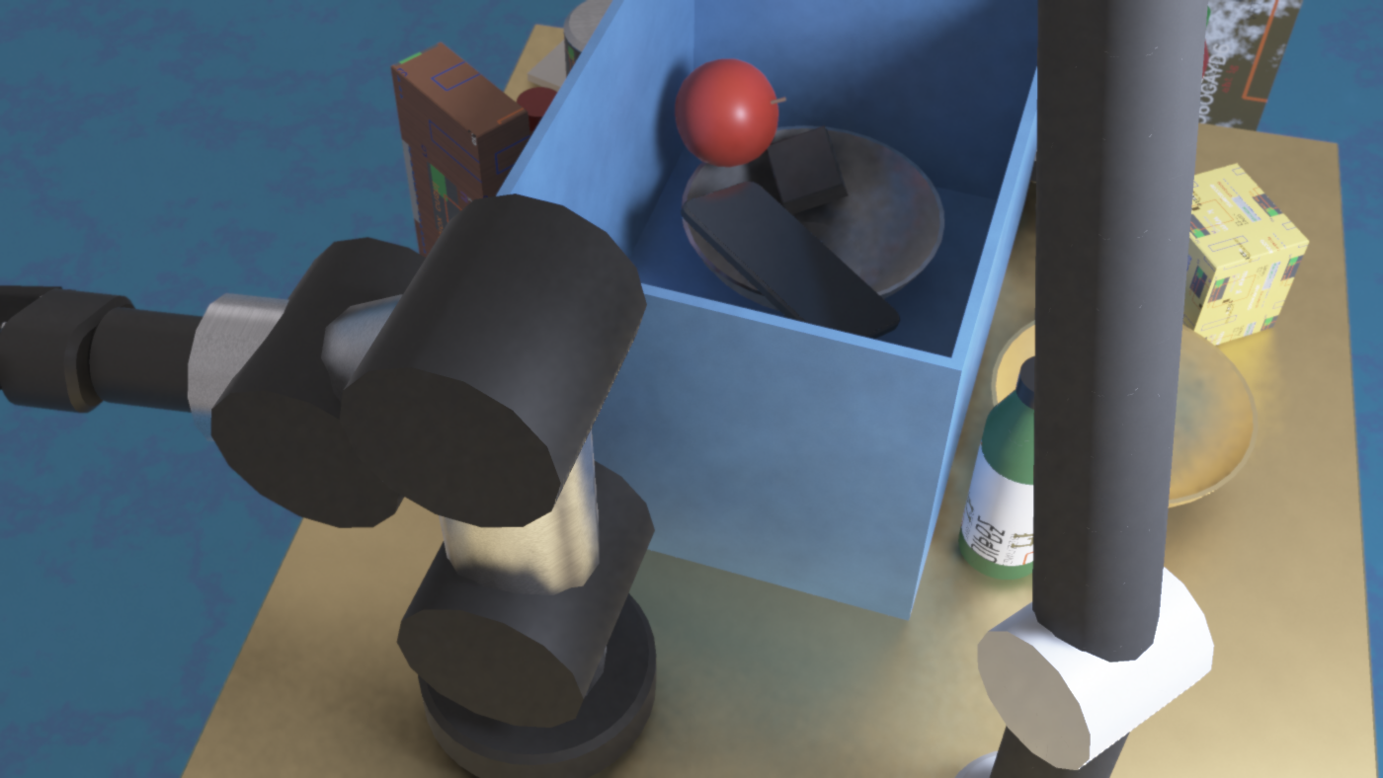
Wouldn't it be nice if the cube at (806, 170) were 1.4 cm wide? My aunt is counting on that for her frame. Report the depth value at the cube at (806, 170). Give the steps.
Actual size ≈ 4.4 cm
Opposite edges: (775, 180), (837, 160)
Size in pixels = √((837 − 775)² + (180 − 160)²) = 65 px
Focal length ≈ 1620 px
Distance from the camera = focal length × actual size ÷ size in pixels = 1620 × 4.4 ÷ 65 = 109.7 cm
